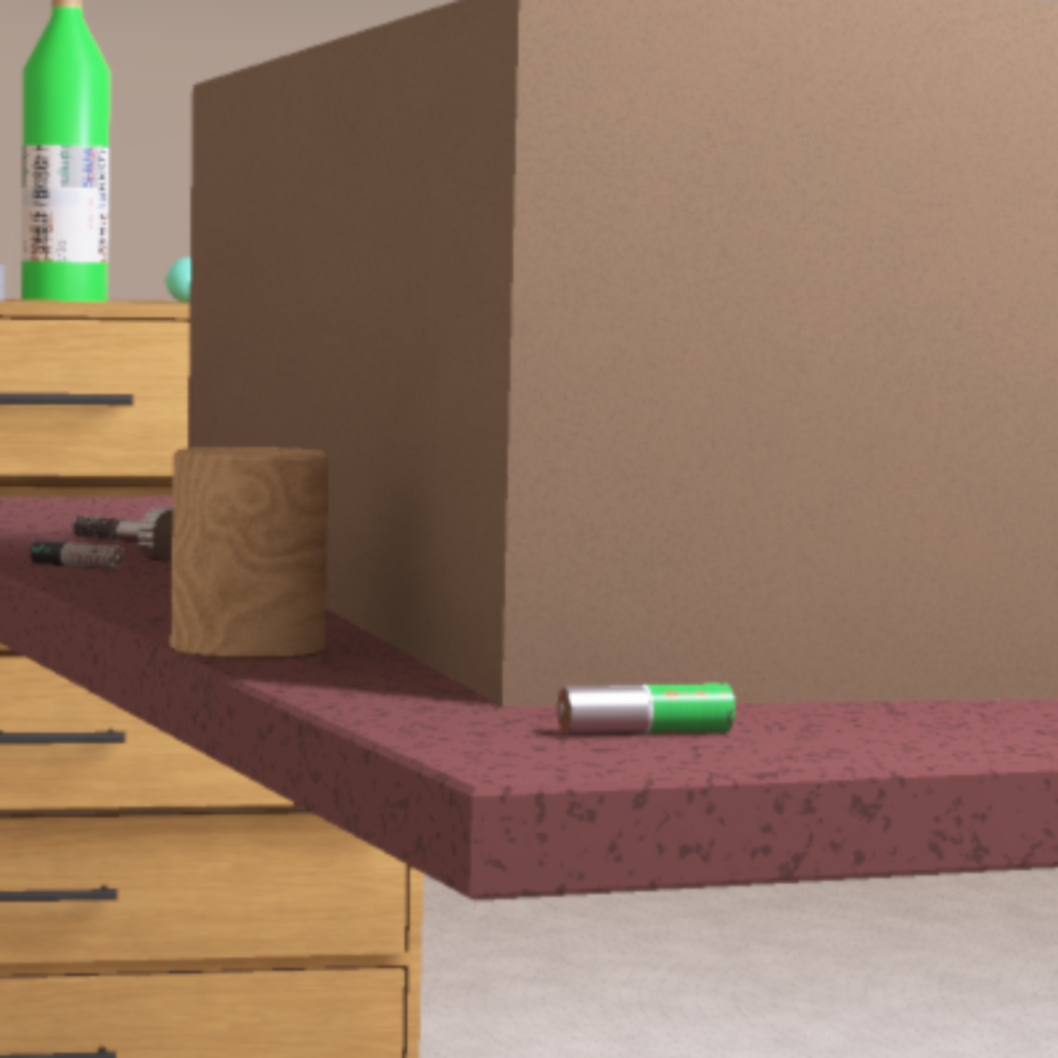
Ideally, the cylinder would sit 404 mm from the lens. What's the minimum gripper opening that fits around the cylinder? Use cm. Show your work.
Distance ≈ 103.7 cm
Edges: (173, 554), (324, 554)
Size in pixels = 324 − 173 = 151 px
Focal length ≈ 3040 px
True size = distance × size in pixels ÷ focal length = 103.7 × 151 ÷ 3040 = 5.2 cm
